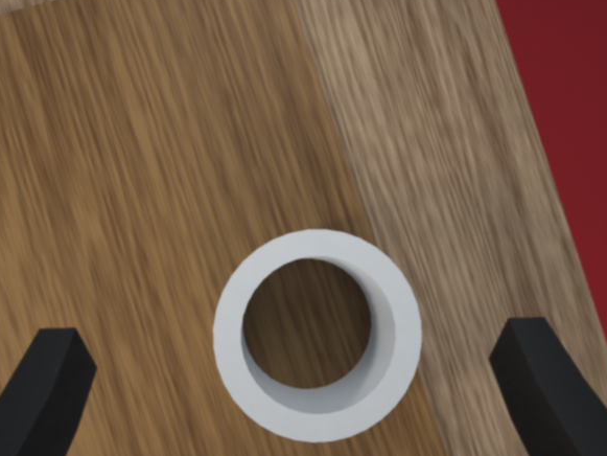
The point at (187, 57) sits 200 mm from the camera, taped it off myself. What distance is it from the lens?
200 mm

